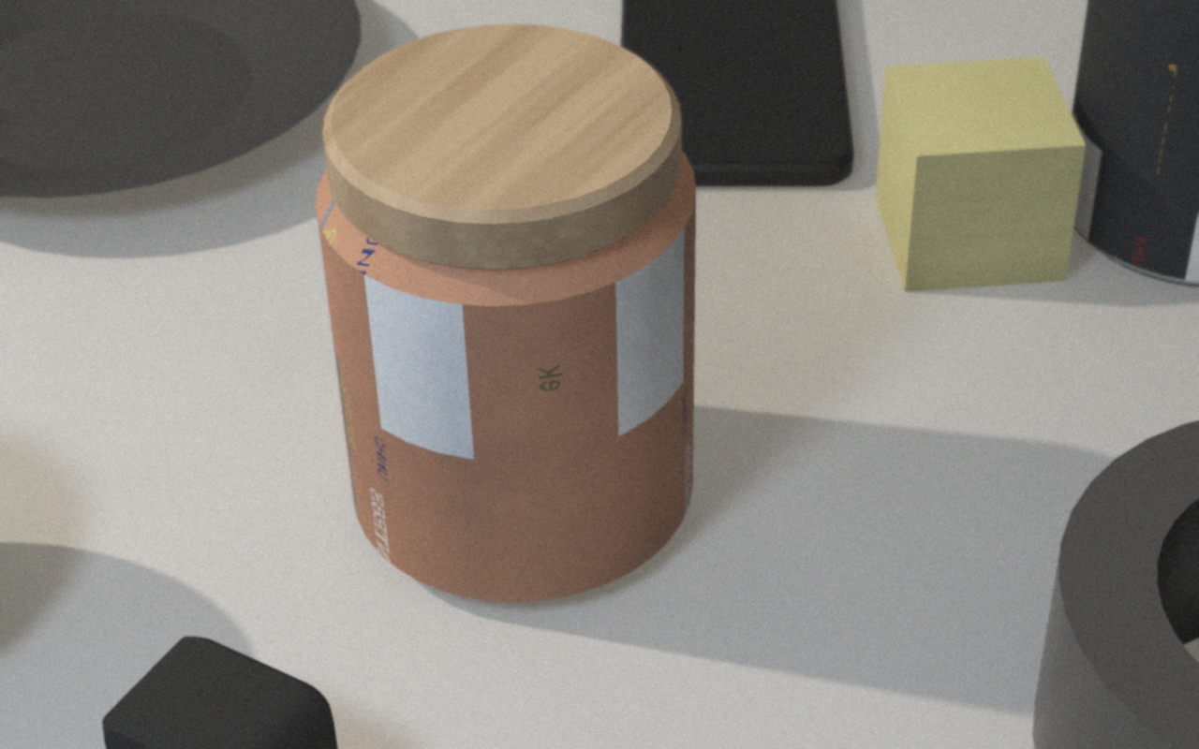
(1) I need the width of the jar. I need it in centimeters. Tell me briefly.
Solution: Around 7.9 cm, I'd say.
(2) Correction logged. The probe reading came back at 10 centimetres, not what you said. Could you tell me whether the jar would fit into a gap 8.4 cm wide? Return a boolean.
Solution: False
